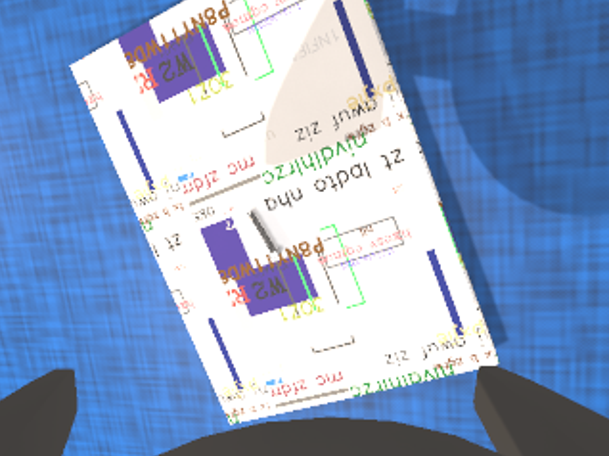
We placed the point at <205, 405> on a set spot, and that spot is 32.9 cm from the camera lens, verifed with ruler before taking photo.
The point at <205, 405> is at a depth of 32.9 cm.
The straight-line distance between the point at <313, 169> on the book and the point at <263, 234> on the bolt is 4 cm.
